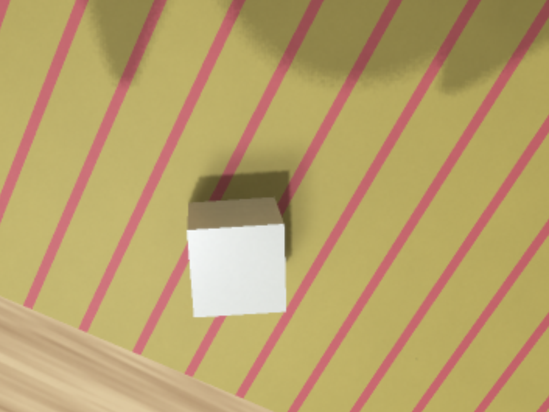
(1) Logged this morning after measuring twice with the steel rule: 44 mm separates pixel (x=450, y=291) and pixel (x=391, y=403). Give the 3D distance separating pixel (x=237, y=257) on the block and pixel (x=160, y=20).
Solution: 68 mm
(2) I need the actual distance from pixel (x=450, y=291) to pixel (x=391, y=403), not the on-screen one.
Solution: 44 mm
